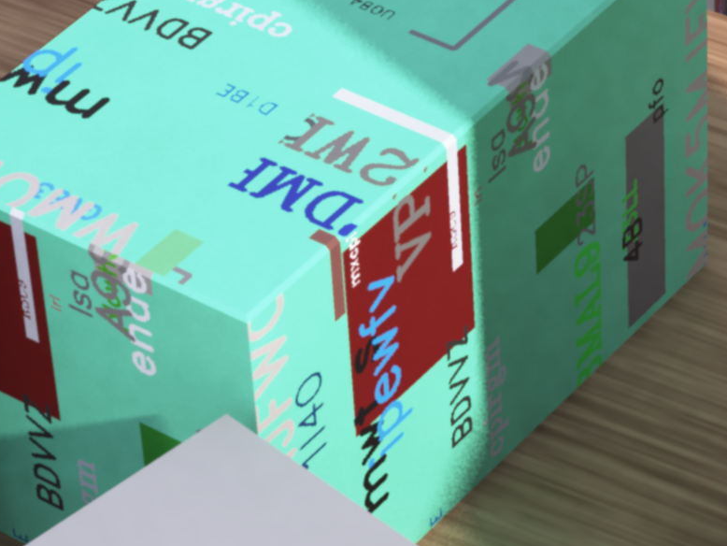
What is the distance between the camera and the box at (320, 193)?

approx. 0.641 meters

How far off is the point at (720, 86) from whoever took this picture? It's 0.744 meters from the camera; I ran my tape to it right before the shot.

0.744 meters

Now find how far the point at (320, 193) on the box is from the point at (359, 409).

approx. 0.036 meters

